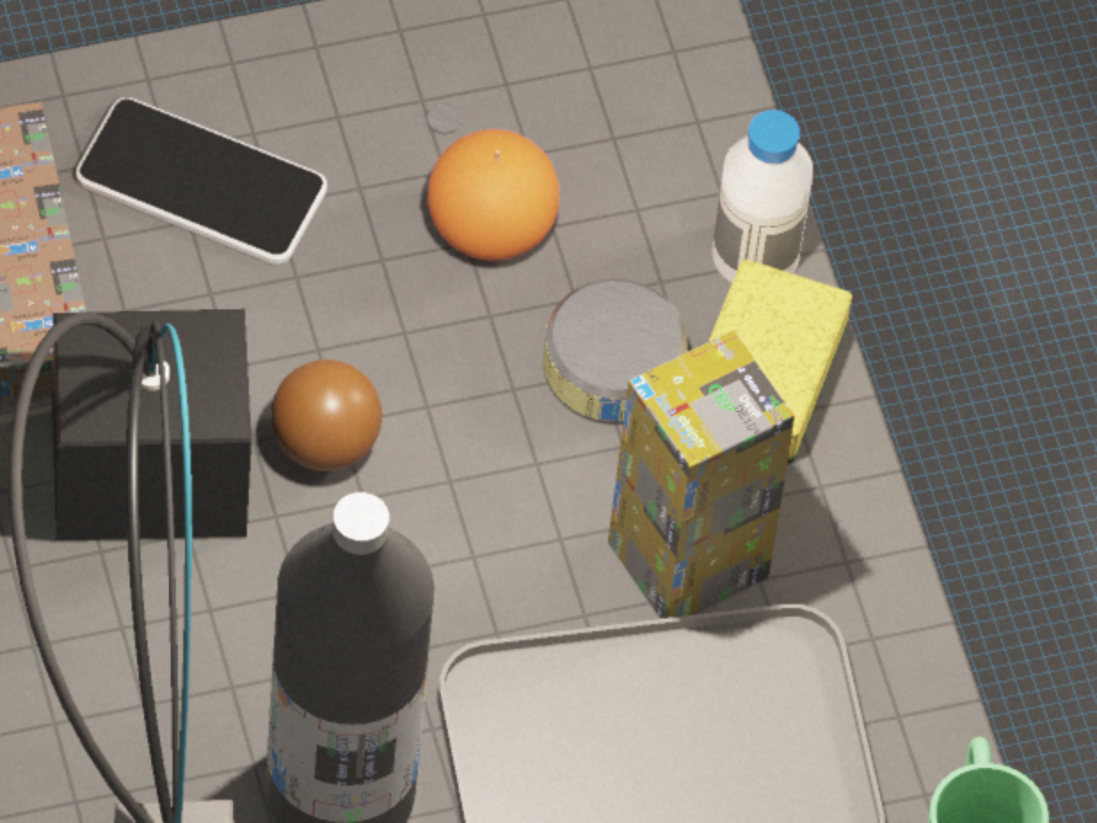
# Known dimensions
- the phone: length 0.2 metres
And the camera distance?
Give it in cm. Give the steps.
Actual span ≈ 20.0 cm (as stated)
Opposite edges: (95, 138), (307, 223)
Span in pixels = √((307 - 95)² + (223 - 138)²) = 228 px
Focal length ≈ 7820 px
Distance from the camera = focal length × actual span / span in pixels = 7820 × 20.0 / 228 = 686.0 cm
